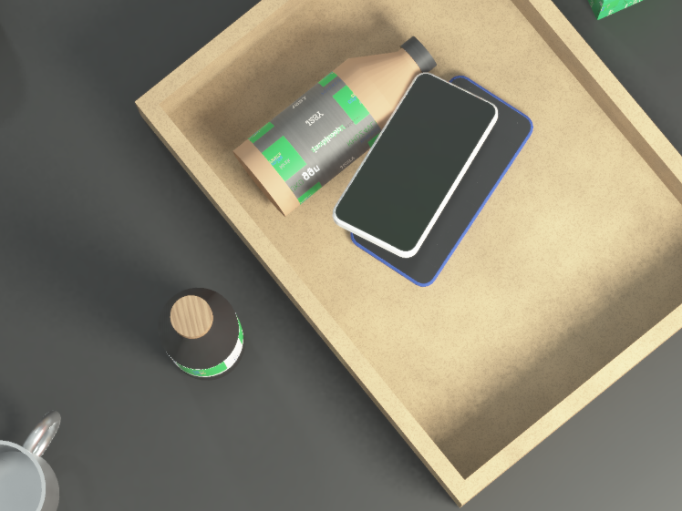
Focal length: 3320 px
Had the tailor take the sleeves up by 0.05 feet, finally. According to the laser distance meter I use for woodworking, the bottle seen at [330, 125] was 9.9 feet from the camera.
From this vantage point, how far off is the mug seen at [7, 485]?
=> About 10 feet
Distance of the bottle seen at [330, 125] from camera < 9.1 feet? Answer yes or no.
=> No
